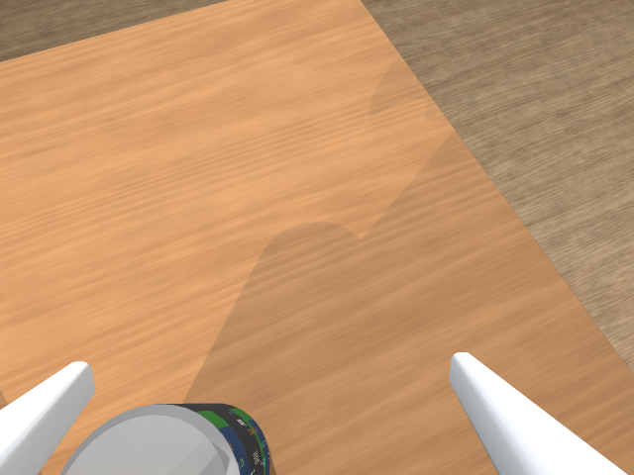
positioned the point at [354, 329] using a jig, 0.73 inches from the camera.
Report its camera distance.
It looks closer to 10.9 inches, so I'd double-check that 0.73 inches.
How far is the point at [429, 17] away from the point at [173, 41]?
Around 62.9 inches.
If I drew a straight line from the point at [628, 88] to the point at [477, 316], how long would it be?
I'd say 69.6 inches.
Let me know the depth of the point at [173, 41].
Depth: 15.4 inches.
